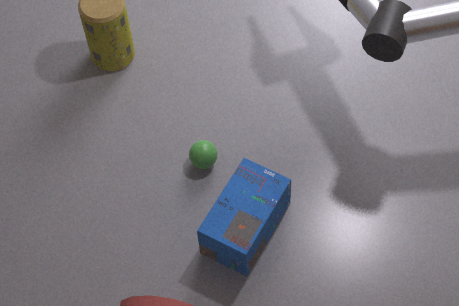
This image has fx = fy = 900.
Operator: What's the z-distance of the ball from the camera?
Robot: Approx. 124 cm.
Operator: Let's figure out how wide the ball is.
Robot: Approx. 3.9 cm.
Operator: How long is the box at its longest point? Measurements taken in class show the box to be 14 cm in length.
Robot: 14 cm.
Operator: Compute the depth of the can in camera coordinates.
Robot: Approx. 129 cm.
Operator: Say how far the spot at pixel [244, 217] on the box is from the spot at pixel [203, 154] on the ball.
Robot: Approx. 13.2 cm.
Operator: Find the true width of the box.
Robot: Approx. 9.1 cm.
